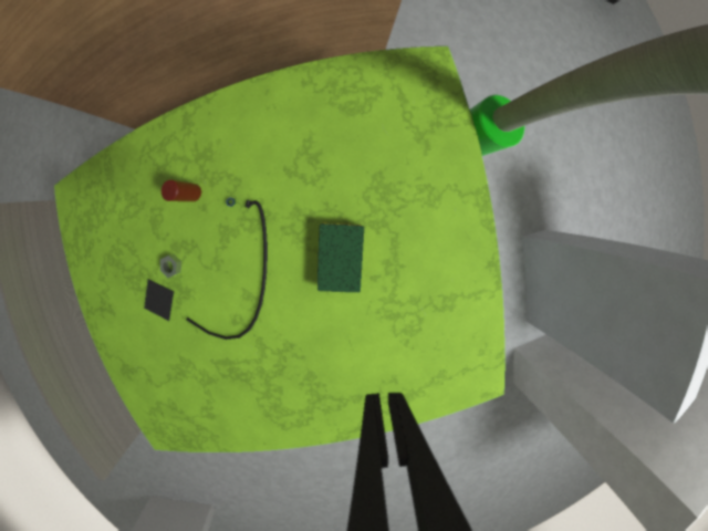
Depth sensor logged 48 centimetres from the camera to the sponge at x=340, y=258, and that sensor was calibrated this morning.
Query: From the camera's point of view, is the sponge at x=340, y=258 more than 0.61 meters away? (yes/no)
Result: No.
